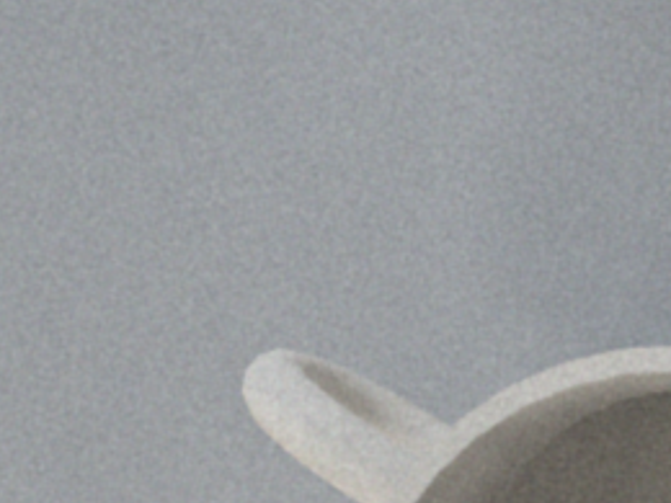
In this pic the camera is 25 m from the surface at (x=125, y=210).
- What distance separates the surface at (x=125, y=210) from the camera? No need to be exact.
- I think there's been a mix-up: it looks like 25 cm, not 25 m.
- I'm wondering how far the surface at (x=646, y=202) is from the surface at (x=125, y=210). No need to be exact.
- Estimated: 11 cm.
